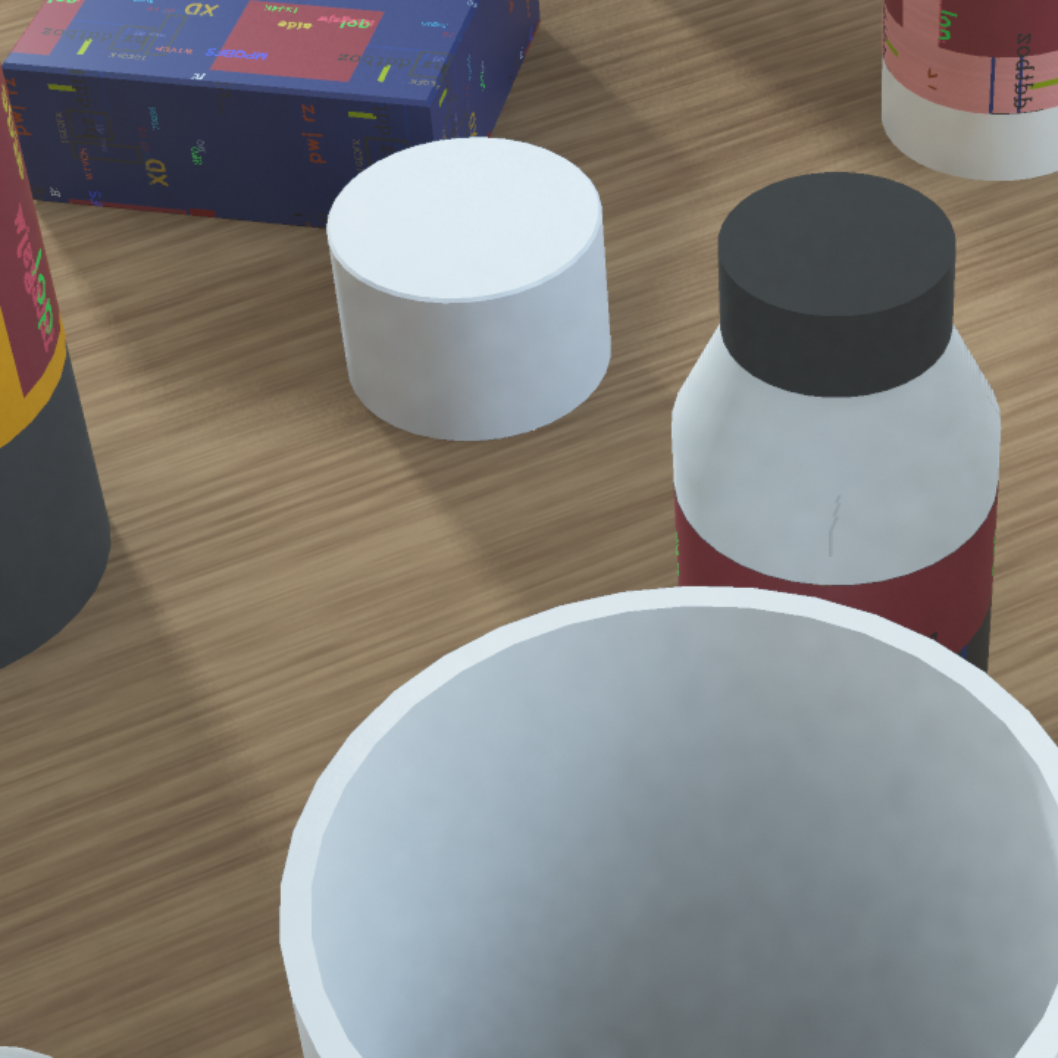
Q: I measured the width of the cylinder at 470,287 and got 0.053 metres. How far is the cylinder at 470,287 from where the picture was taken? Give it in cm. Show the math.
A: Actual size = 5.3 cm (as stated)
Edge pixels: (339, 308), (604, 270)
Size in the image = sqrt((604 - 339)**2 + (308 - 270)**2) = 268 px
Focal length ~ 2770 px
Depth = focal length * actual size / size in the image = 2770 * 5.3 / 268 = 54.8 cm
